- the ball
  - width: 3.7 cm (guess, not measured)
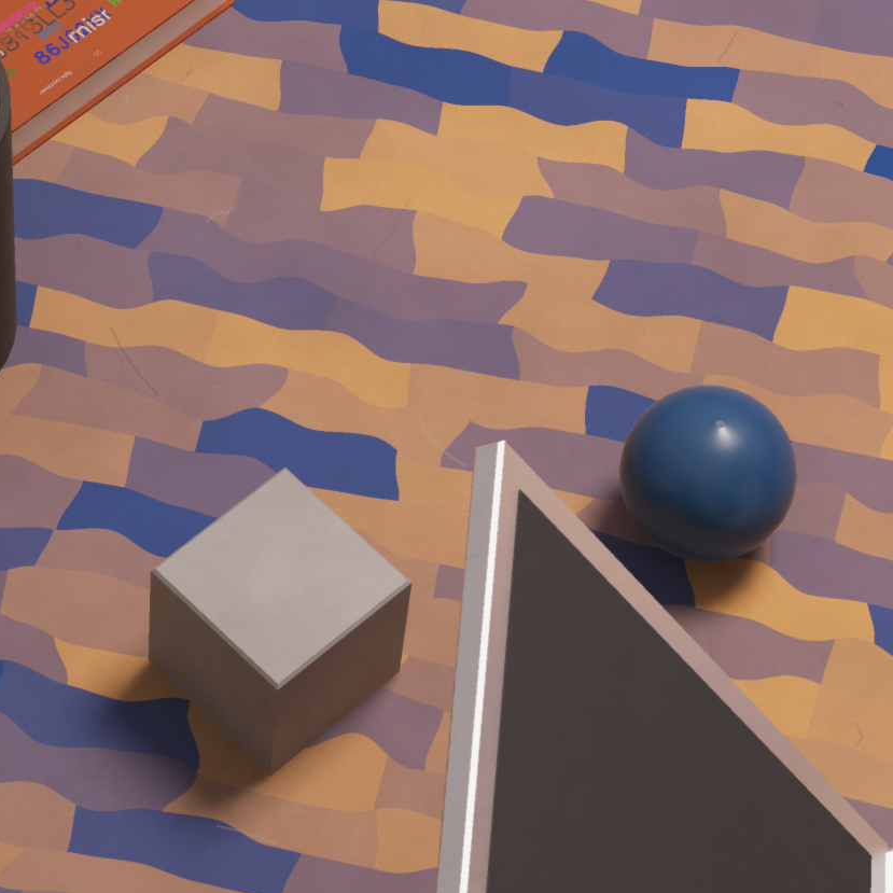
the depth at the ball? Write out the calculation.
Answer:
Physical span ~ 5.0 cm
Edge pixels: (646, 535), (771, 410)
Span in the image = sqrt((771 - 646)**2 + (535 - 410)**2) = 177 px
Focal length ~ 3800 px
Distance from the camera = focal length * physical span / span in the image = 3800 * 5.0 / 177 = 107.3 cm
